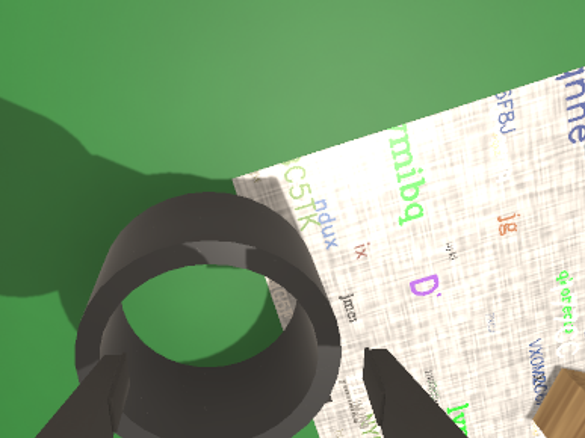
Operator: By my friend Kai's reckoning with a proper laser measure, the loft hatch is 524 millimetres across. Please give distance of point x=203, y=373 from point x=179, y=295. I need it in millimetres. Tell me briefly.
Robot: Estimated: 39 mm.
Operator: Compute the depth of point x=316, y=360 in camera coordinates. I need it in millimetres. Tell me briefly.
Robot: Estimated at 198 mm.
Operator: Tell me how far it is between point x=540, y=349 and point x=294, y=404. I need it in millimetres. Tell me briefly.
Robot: About 132 mm apart.
